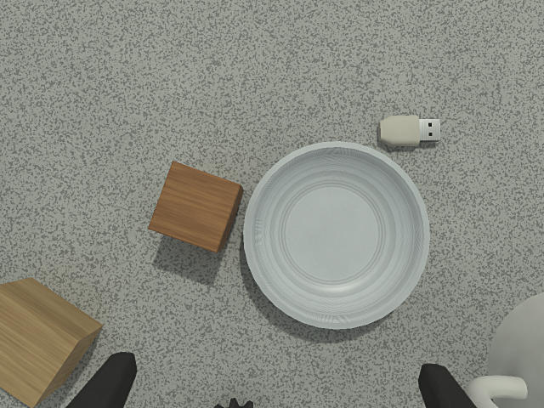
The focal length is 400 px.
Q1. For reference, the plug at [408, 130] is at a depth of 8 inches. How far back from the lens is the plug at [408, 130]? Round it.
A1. 8 inches.

